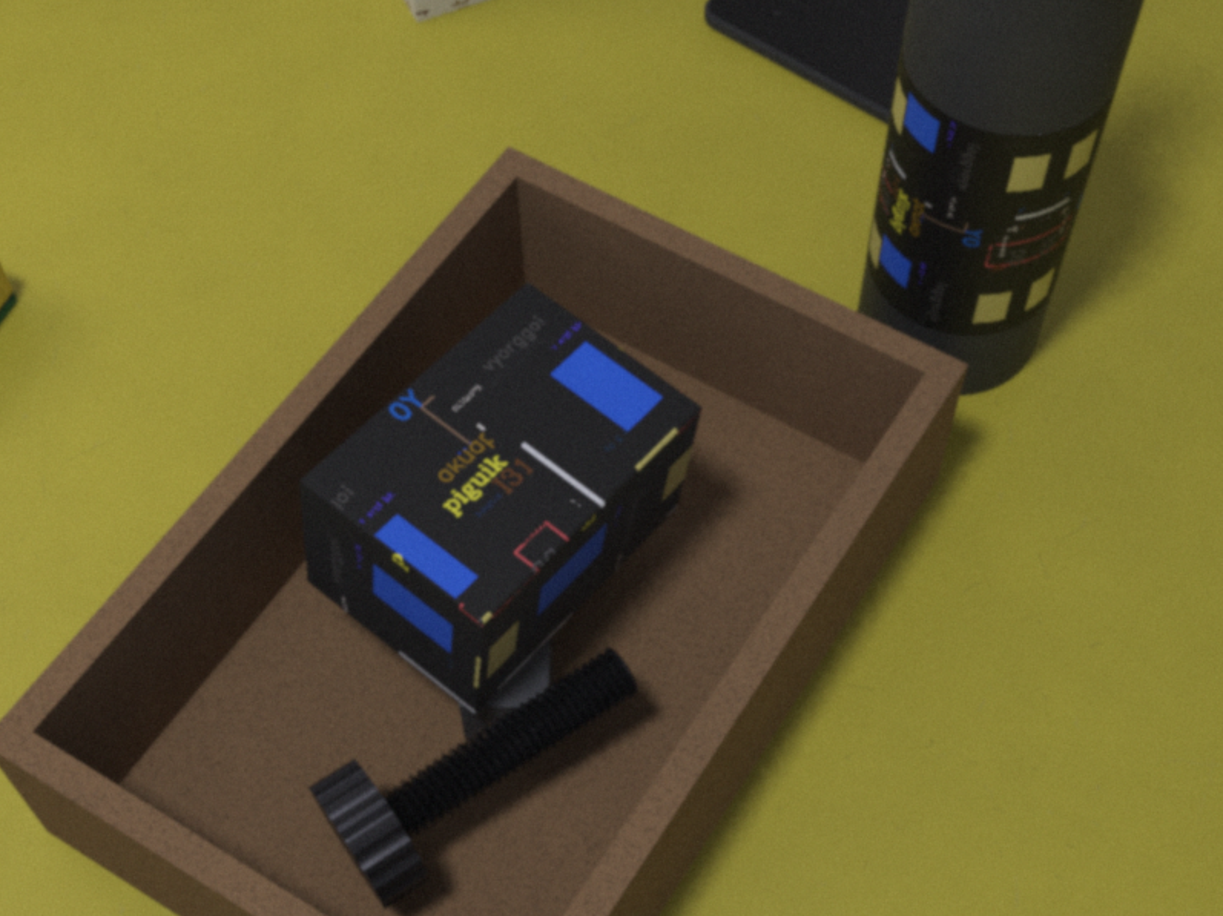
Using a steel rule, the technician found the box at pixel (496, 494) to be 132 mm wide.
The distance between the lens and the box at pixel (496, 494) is 598 mm.
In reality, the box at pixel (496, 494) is 132 mm wide.
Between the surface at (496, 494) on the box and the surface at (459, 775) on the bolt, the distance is 97 mm.
